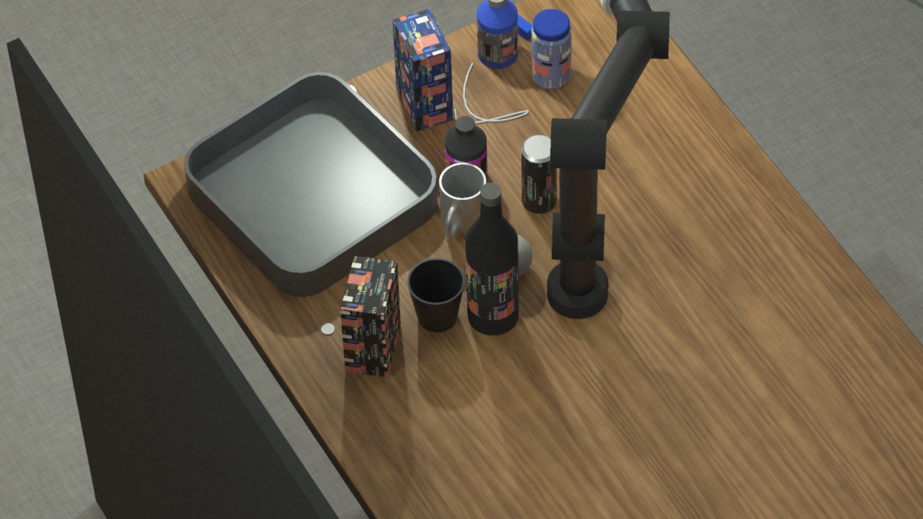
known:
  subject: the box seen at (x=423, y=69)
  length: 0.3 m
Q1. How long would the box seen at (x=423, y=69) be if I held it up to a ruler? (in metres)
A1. 0.3 m.

